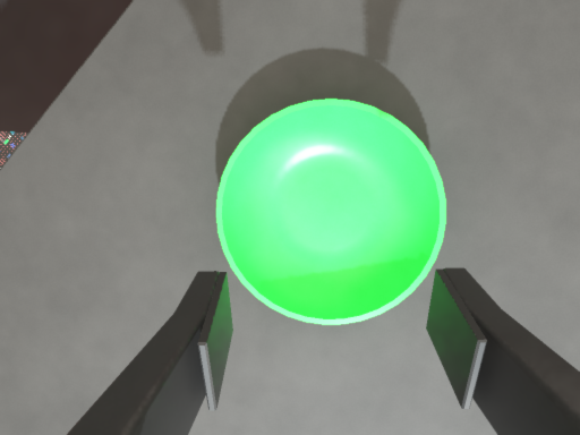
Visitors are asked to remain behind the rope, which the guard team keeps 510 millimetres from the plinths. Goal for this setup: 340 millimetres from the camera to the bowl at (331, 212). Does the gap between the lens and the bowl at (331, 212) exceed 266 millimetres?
no
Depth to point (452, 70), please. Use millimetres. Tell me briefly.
Roughly 209 millimetres.
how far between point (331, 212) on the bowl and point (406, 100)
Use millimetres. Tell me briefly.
74 millimetres or so.
